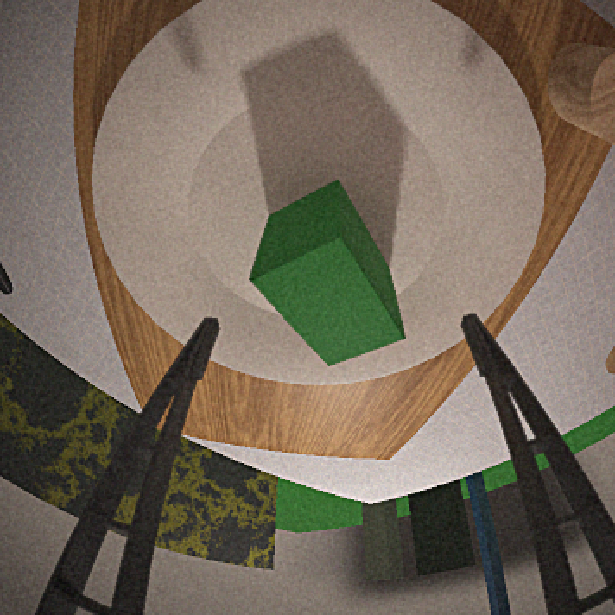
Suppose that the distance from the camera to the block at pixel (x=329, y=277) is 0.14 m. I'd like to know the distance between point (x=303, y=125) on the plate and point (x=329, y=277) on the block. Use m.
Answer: 0.079 m.
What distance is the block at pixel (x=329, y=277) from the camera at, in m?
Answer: 0.14 m.
